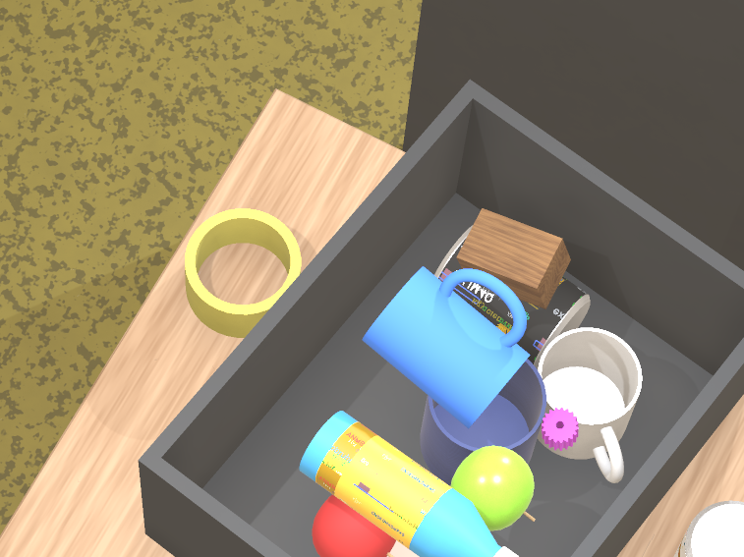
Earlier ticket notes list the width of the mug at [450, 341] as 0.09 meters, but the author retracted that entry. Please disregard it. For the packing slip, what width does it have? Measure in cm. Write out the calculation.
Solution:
Depth ≈ 196.3 cm
Edge pixels: (403, 286), (511, 376)
Span in pixels = √((511 - 403)² + (376 - 286)²) = 141 px
Focal length ≈ 2650 px
True span = depth × span in pixels / focal length = 196.3 × 141 / 2650 = 10.4 cm
